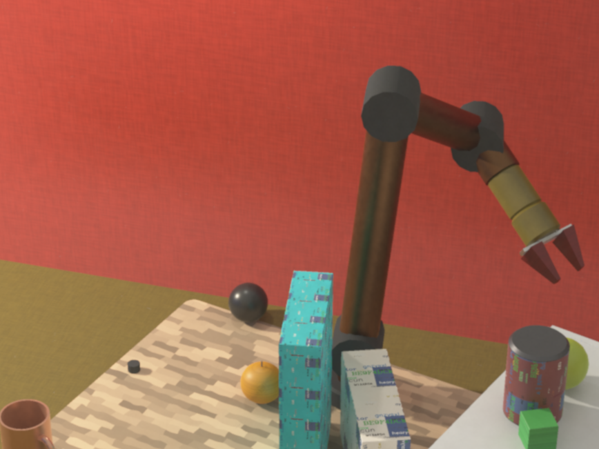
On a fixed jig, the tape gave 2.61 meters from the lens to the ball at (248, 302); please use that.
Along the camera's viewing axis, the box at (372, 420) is 2.18 meters out.
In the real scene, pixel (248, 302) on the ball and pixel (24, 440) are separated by 0.51 meters, point to point.
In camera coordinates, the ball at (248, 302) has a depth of 2.61 meters.
